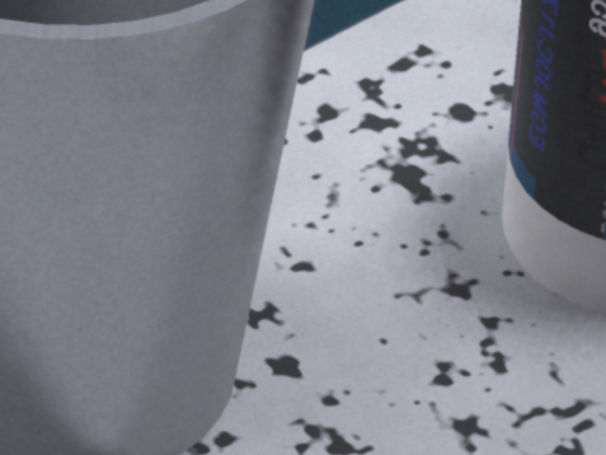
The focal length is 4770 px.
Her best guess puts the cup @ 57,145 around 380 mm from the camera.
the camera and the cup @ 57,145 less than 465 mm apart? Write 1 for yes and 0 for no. 0
